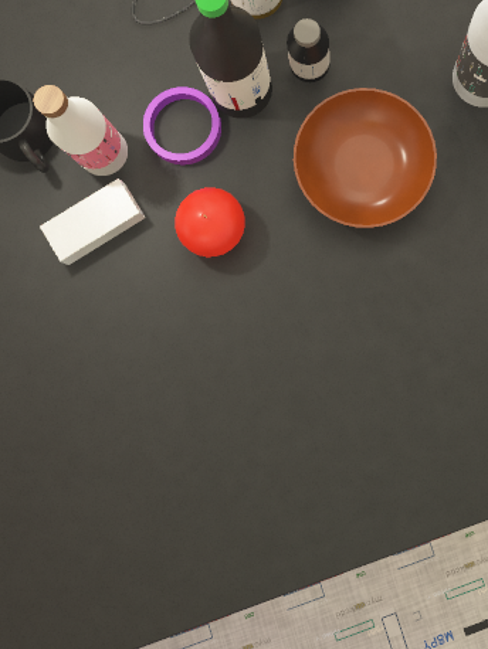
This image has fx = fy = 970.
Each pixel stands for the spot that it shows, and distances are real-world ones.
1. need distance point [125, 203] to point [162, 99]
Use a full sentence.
The direct distance between point [125, 203] and point [162, 99] works out to 13.7 cm.
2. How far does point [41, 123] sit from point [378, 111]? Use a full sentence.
Measured point to point, point [378, 111] and point [41, 123] are 40.1 cm apart.
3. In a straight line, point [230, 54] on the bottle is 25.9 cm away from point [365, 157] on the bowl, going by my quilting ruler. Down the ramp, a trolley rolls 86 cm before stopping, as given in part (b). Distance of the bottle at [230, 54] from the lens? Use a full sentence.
The range from the camera to the bottle at [230, 54] is 97.9 cm.
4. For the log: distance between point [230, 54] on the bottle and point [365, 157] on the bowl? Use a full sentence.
Between point [230, 54] on the bottle and point [365, 157] on the bowl, the distance is 25.9 cm.
